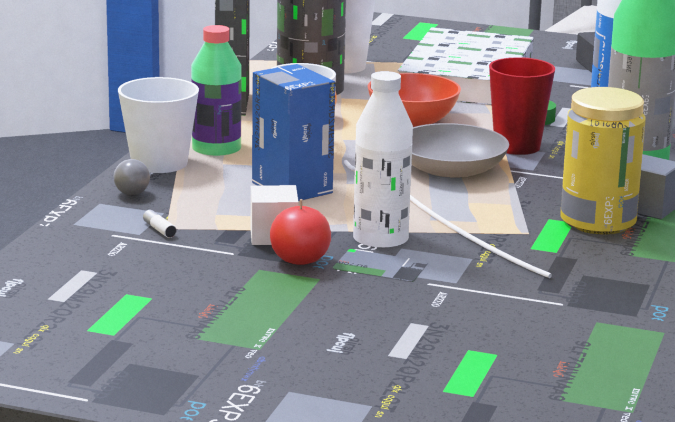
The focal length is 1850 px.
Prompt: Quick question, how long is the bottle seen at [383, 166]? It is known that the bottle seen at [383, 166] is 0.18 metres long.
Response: 0.18 metres

